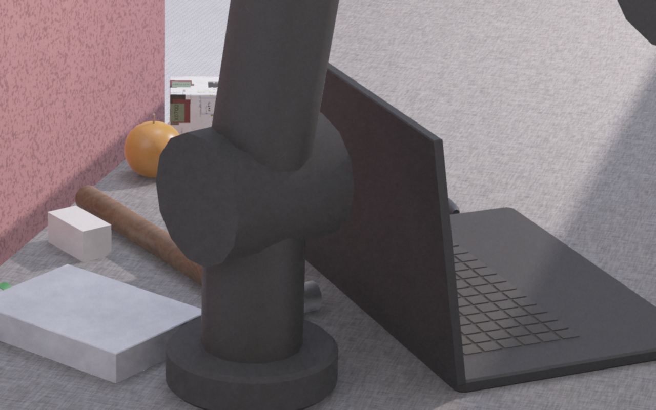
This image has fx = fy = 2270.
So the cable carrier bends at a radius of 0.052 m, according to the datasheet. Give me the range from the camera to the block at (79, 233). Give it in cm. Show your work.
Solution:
True size ≈ 4.3 cm
Opposite edges: (68, 253), (90, 214)
Apparent size = √((90 - 68)² + (253 - 214)²) = 45 px
Depth = focal length × true size / apparent size = 2270 × 4.3 / 45 = 216.9 cm
